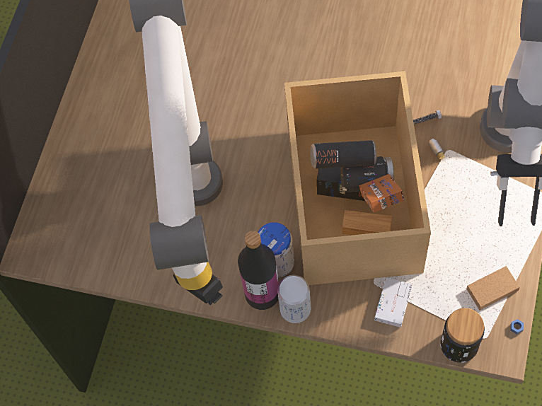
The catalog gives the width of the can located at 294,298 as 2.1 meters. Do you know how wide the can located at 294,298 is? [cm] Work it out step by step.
2.1 meters can't be right, so I'll go by the picture.
Distance ≈ 228.1 cm
Edge pixels: (278, 300), (309, 298)
Span in the image = √((309 − 278)² + (300 − 298)²) = 31 px
Focal length ≈ 1120 px
Real span = distance × span in the image / focal length = 228.1 × 31 / 1120 = 6.3 cm
